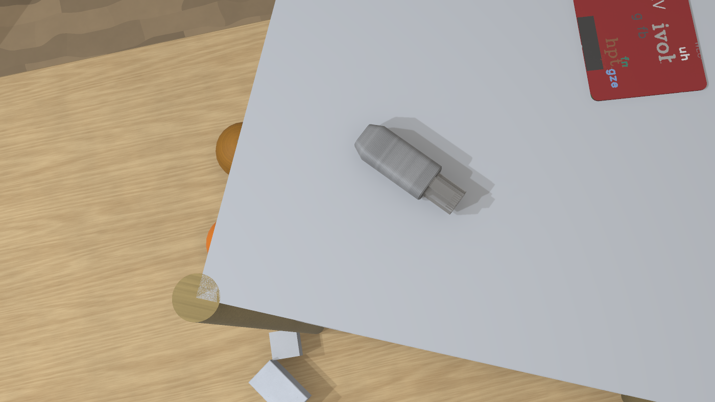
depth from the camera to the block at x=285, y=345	80.9 cm
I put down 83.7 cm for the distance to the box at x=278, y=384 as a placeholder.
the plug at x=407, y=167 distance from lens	29.4 cm
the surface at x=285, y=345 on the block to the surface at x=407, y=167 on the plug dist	56.1 cm
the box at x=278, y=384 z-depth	78.8 cm
